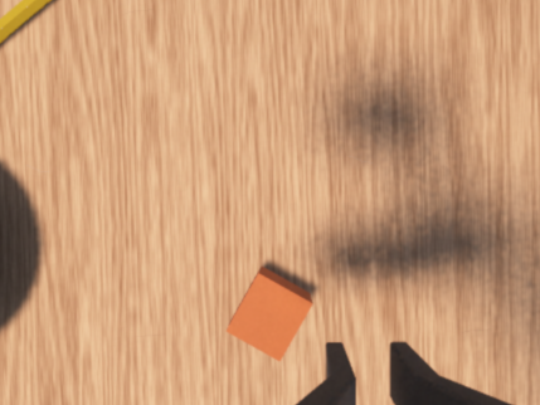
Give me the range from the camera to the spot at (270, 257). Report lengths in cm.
roughly 28 centimeters
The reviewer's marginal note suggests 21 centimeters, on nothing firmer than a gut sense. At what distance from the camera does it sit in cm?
roughly 28 centimeters
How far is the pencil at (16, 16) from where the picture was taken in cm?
roughly 27 centimeters
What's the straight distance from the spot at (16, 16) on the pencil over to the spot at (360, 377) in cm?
roughly 33 centimeters
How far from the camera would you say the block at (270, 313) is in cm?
roughly 25 centimeters
